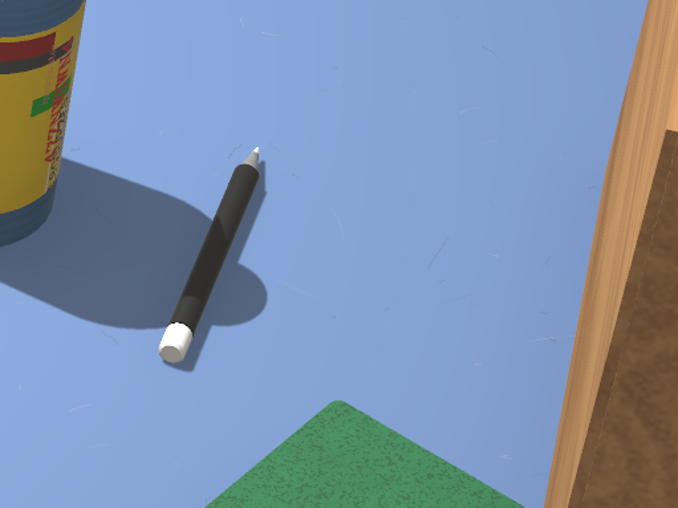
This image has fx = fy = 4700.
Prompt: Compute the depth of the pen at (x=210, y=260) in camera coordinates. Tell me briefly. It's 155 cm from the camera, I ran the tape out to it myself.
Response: It's 155 cm away.

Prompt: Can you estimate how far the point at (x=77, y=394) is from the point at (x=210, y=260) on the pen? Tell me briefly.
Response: I get 8 cm.

